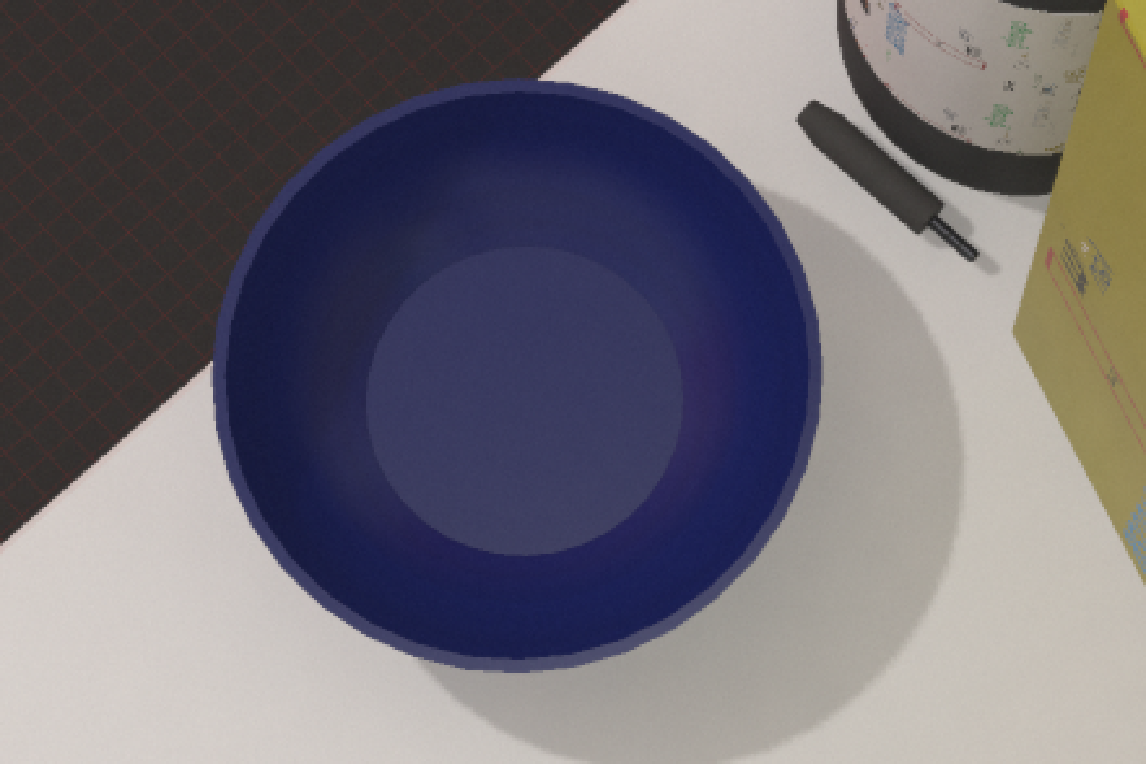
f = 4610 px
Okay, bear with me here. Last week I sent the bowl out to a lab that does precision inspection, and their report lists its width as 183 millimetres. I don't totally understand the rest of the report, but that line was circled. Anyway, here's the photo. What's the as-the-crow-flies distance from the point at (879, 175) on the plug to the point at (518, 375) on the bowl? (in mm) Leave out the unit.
129

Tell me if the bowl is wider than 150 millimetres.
Yes.

